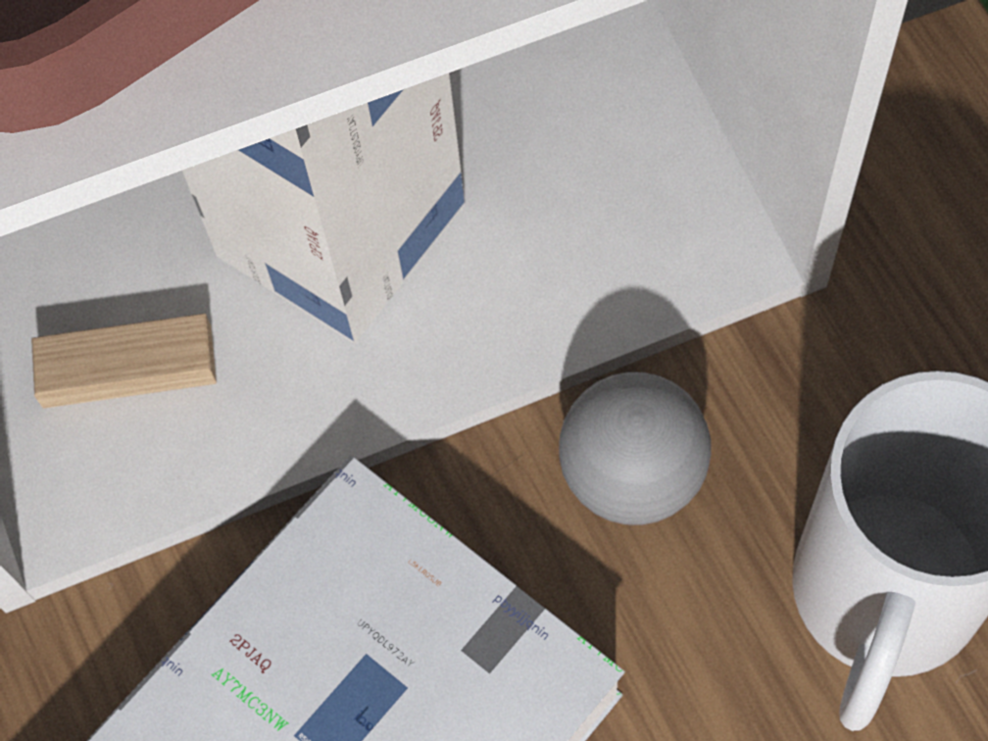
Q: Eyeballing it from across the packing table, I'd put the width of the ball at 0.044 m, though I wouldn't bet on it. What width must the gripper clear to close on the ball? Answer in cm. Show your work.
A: Depth ≈ 66.6 cm
Edge pixels: (560, 448), (710, 448)
Apparent size = 710 − 560 = 150 px
Focal length ≈ 1820 px
True size = depth × apparent size ÷ focal length = 66.6 × 150 ÷ 1820 = 5.5 cm
